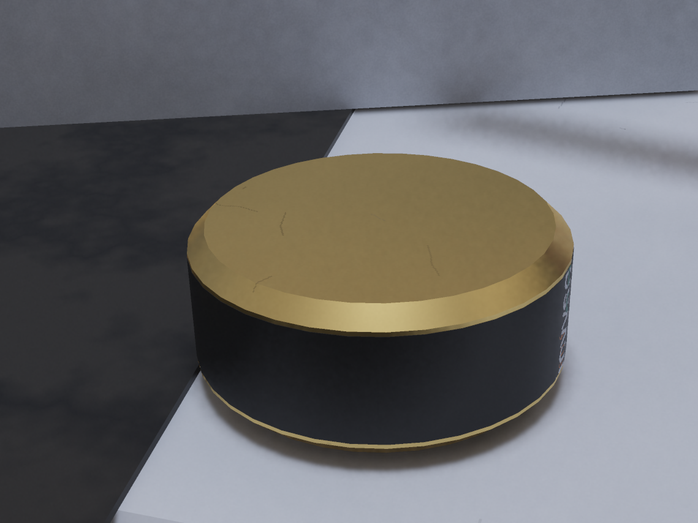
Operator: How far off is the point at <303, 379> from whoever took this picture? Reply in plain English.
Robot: Roughly 0.216 m.
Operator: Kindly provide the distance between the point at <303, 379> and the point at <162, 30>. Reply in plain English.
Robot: approx 0.214 m
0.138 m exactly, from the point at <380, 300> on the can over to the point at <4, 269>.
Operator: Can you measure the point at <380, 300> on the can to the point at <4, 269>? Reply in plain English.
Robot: Straight line: 0.138 m.
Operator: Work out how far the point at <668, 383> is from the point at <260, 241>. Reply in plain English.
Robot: I get 0.099 m.
